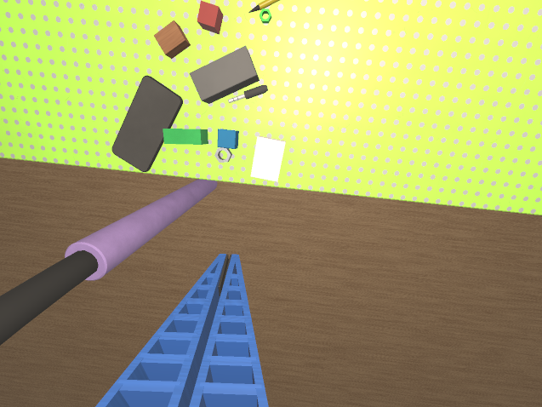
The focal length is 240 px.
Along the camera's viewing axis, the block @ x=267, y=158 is 37 cm out.
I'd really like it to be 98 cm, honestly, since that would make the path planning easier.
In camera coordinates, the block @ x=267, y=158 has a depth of 37 cm.
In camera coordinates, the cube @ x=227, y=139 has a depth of 40 cm.
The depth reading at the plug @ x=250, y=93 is 39 cm.
